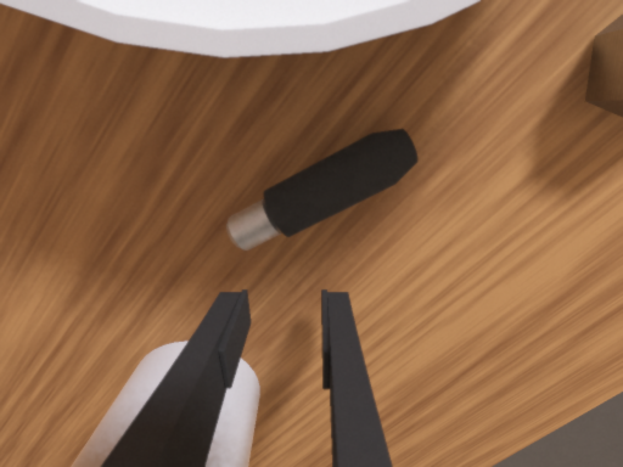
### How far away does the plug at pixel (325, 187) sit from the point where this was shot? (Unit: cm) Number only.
7.1

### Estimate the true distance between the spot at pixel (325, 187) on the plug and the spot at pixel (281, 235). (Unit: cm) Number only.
2.6

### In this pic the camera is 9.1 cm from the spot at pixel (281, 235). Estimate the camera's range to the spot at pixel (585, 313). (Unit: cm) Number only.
10.4

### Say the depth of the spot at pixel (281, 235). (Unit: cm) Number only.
9.1

